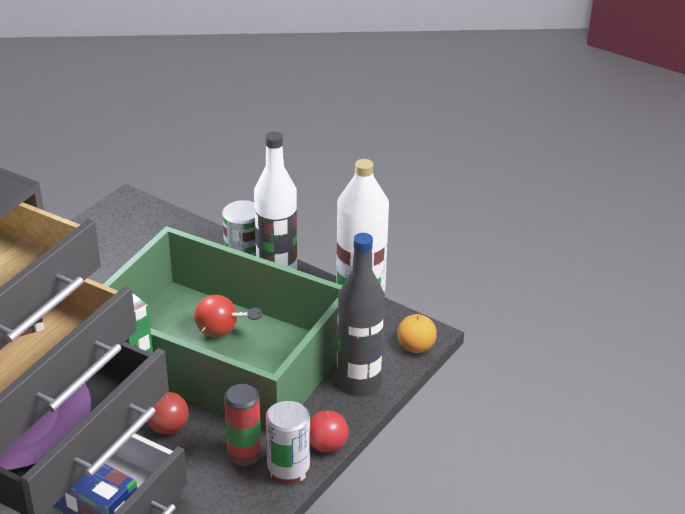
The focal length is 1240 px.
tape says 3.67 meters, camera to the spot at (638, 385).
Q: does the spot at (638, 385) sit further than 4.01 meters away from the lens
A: No.
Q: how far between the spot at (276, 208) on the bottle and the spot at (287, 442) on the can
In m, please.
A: 0.55 meters.
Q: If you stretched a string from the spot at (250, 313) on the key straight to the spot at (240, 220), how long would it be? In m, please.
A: 0.24 meters.
